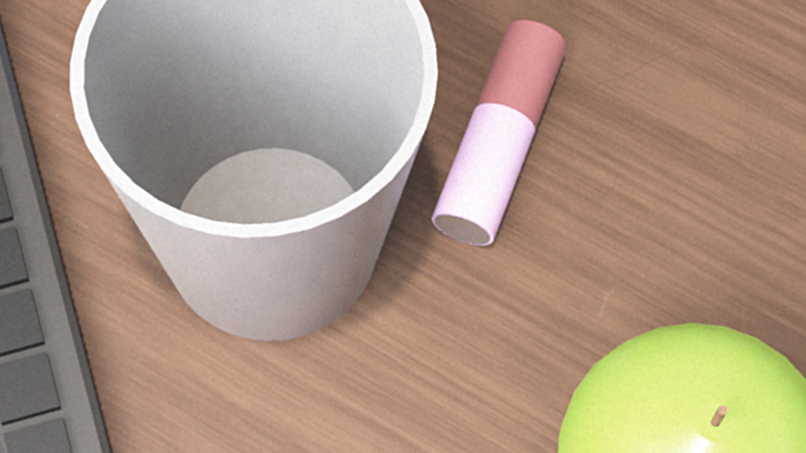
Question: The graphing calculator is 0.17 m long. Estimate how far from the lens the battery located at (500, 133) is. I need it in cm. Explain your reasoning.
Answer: Actual size ≈ 6.7 cm
Opposite edges: (458, 240), (542, 25)
Apparent size = √((542 - 458)² + (240 - 25)²) = 231 px
Focal length ≈ 1970 px
Distance from the camera = focal length · actual size / apparent size = 1970 · 6.7 / 231 = 57.1 cm
